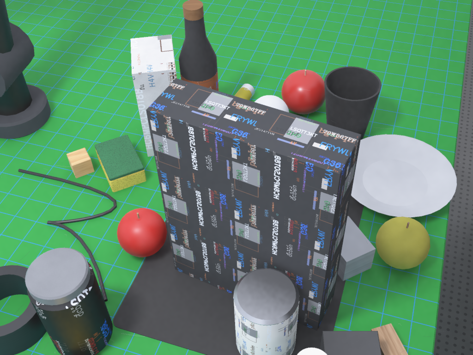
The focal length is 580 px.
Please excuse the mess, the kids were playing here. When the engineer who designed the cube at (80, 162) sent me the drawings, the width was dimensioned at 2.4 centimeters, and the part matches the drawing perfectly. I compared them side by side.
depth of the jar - 47.7 centimeters
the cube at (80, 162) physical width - 2.4 centimeters
